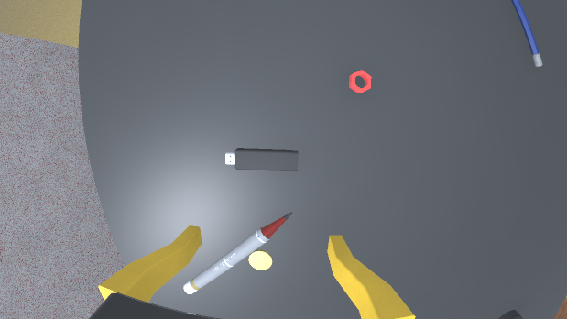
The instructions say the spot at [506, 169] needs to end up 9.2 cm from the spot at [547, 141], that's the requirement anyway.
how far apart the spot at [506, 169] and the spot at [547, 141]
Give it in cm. 8.3 cm
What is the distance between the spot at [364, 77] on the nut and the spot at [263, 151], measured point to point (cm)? 8 cm
